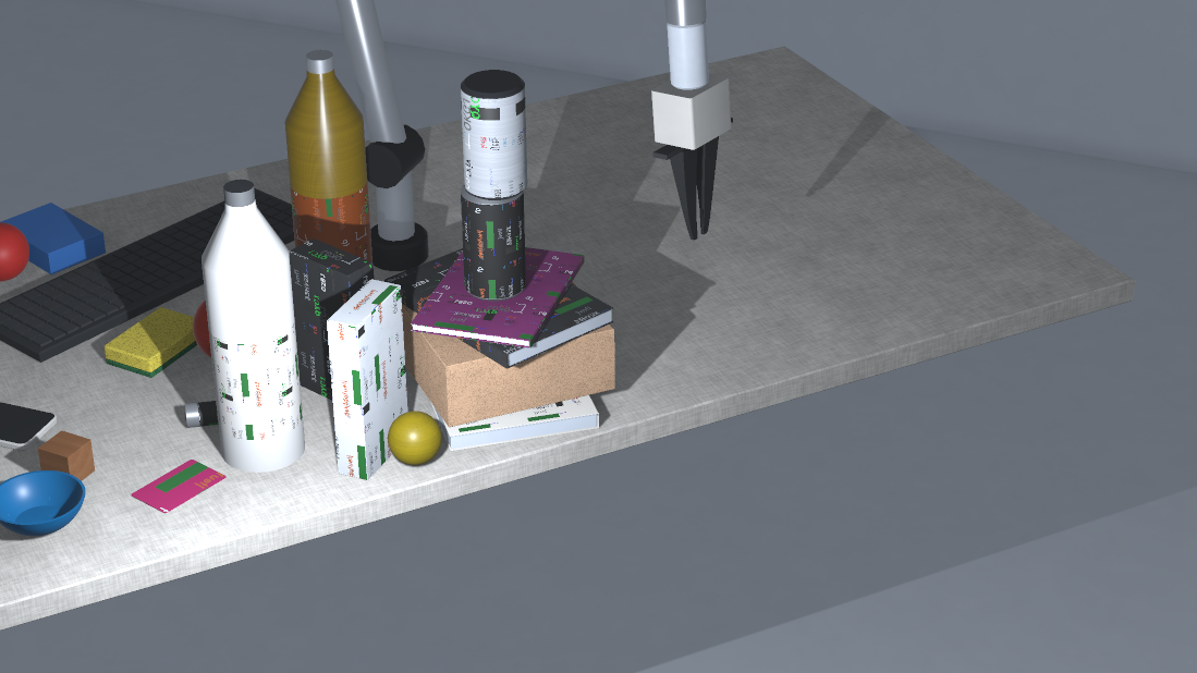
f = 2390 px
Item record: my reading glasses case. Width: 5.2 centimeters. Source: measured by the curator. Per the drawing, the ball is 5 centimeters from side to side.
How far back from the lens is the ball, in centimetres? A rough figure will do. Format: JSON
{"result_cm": 224}

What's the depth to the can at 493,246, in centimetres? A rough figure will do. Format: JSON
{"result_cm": 228}

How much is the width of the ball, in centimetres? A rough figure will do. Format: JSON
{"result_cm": 5}

